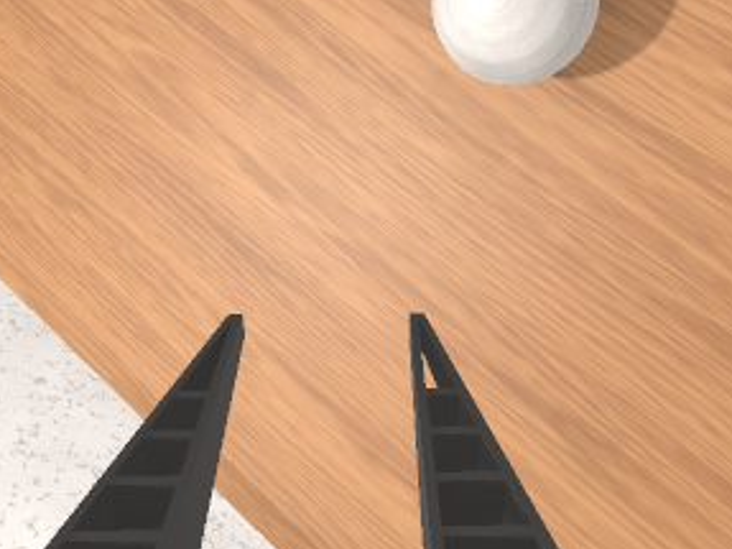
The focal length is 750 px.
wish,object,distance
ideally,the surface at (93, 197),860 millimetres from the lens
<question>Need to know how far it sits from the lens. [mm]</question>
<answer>391 millimetres</answer>
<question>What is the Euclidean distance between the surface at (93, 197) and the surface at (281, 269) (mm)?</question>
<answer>117 millimetres</answer>
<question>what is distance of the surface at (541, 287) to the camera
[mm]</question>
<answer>297 millimetres</answer>
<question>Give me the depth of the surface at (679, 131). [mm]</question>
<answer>265 millimetres</answer>
